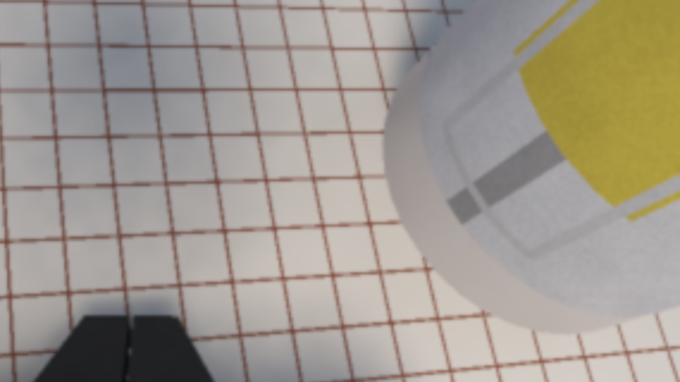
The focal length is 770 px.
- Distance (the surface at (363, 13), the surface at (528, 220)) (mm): 65
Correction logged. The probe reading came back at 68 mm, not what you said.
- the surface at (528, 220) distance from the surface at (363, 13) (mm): 68
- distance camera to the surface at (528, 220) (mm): 137
